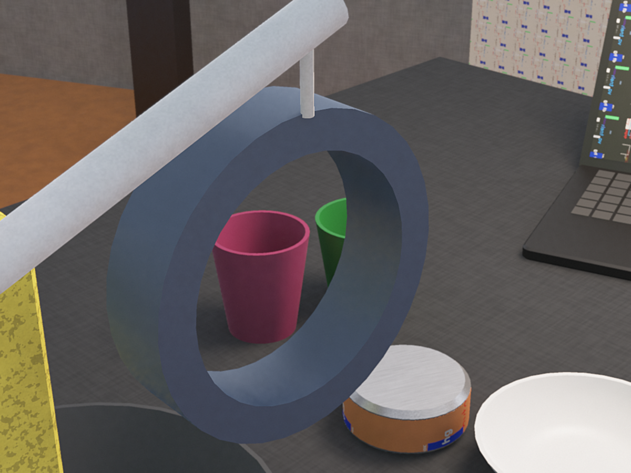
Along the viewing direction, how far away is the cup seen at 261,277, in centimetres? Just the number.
78.5
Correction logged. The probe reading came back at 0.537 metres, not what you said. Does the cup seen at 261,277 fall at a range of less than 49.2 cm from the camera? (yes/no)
No
